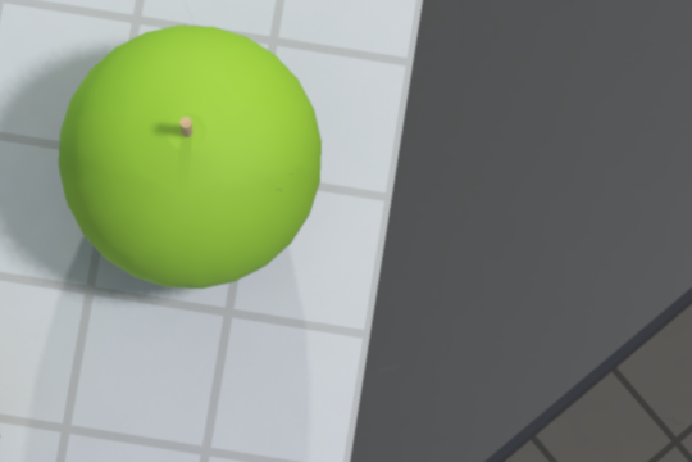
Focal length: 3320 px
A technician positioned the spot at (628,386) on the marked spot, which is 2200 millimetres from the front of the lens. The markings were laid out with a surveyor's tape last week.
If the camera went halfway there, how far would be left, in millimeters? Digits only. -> 1100
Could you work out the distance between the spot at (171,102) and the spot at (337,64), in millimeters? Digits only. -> 94
